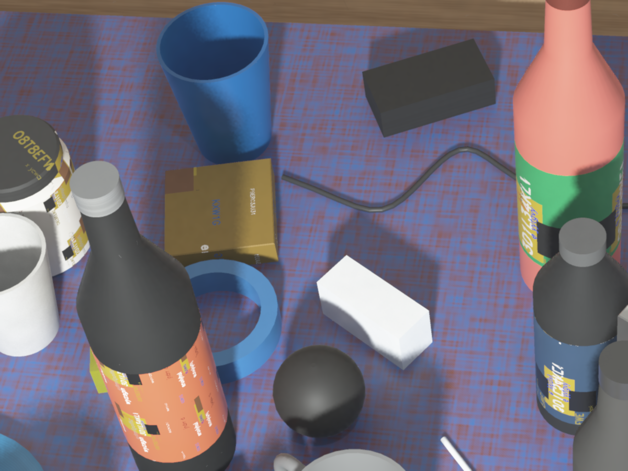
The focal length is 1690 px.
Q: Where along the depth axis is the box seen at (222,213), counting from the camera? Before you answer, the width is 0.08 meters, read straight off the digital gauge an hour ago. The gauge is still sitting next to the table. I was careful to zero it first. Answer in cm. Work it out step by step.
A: Real span: about 8.0 cm (your figure)
Opposite edges: (165, 216), (275, 210)
Span in the image = sqrt((275 - 165)^2 + (216 - 210)^2) = 110 px
Depth = focal length * real span / span in the image = 1690 * 8.0 / 110 = 122.9 cm
